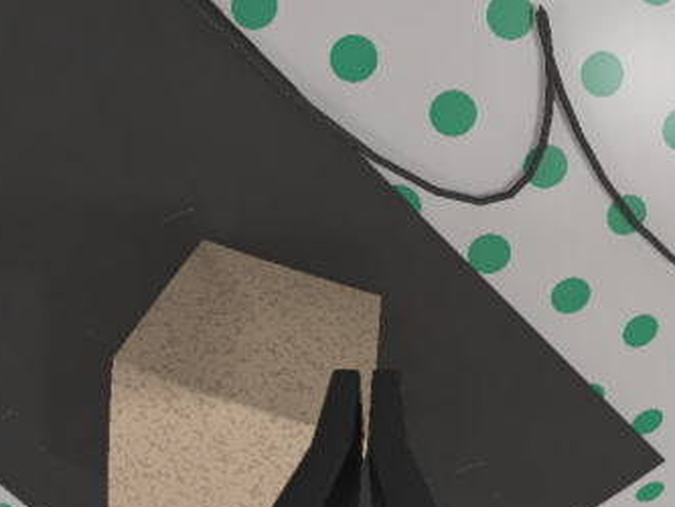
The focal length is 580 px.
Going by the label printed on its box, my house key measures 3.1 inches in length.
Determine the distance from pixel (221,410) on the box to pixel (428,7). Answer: 6 inches
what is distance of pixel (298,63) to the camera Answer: 9 inches
